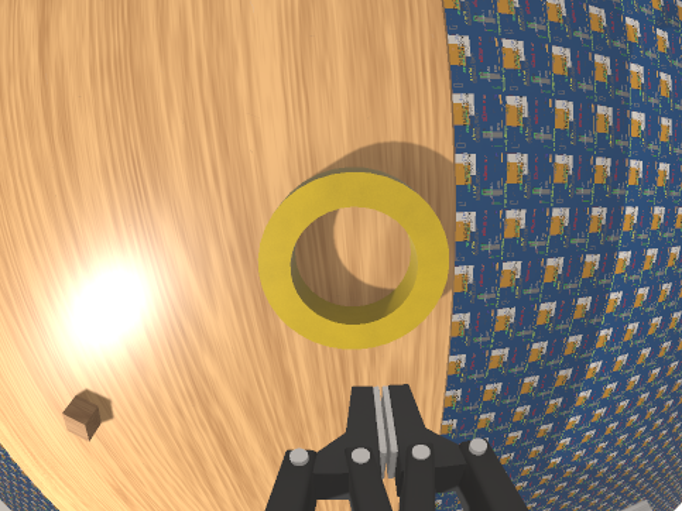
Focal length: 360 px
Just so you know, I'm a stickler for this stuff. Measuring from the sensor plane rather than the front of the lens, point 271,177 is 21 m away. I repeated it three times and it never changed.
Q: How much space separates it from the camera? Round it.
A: 21 m can't be right. It looks like about 21 centimetres.
